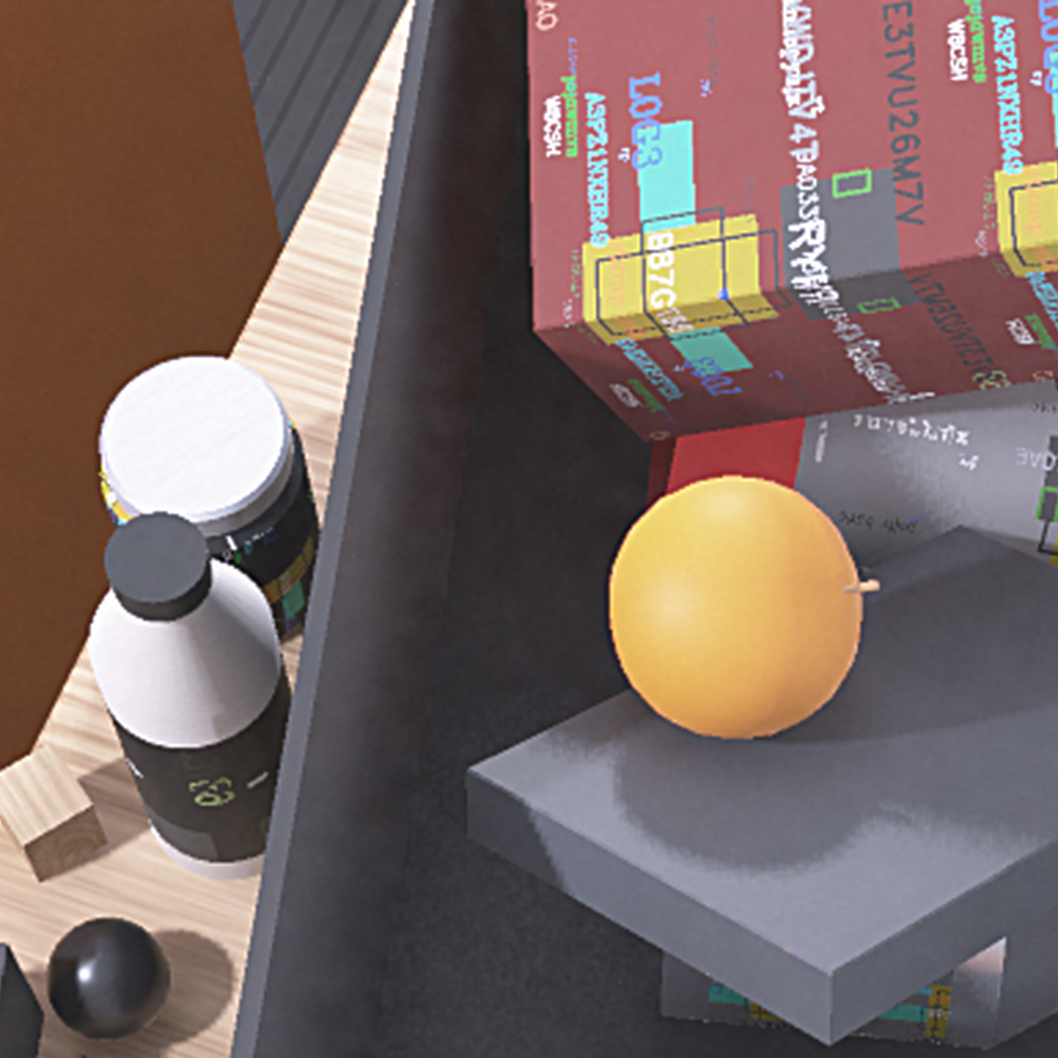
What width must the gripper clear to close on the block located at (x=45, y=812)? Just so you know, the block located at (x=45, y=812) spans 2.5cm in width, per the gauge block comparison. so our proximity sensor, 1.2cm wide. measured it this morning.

2.5cm

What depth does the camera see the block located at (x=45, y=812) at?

approx. 102.7cm

